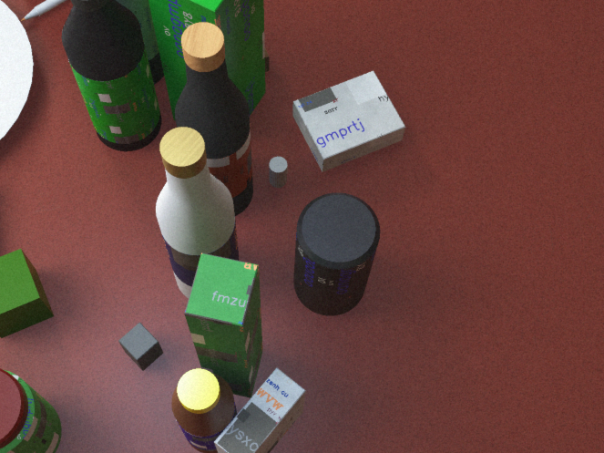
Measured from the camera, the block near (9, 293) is 70.8 cm away.
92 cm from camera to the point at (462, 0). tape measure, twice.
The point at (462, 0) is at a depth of 92 cm.
